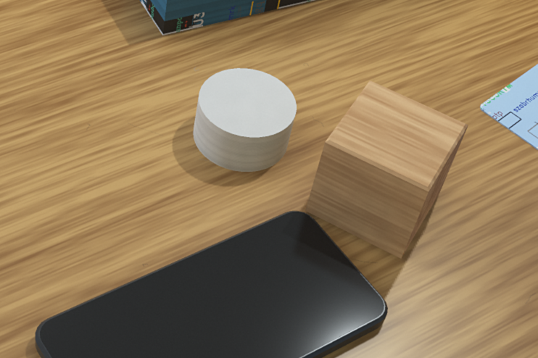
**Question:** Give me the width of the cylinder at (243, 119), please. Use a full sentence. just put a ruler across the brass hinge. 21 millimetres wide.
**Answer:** The cylinder at (243, 119) measures 47 millimetres across.

